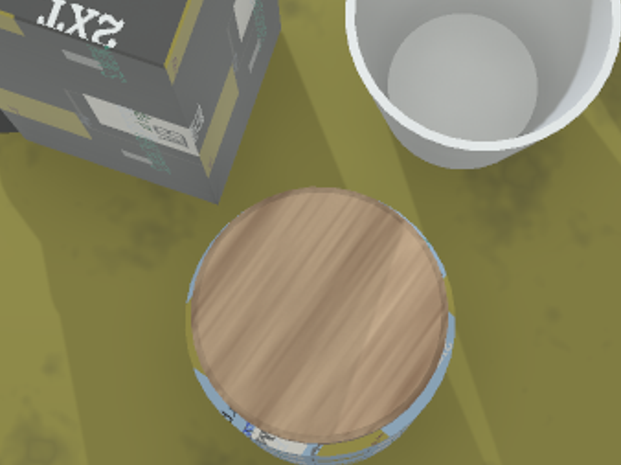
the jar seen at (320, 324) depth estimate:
0.488 meters
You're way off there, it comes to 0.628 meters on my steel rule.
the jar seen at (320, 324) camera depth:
0.628 meters
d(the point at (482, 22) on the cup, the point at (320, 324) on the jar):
0.258 meters
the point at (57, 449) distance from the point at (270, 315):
0.221 meters
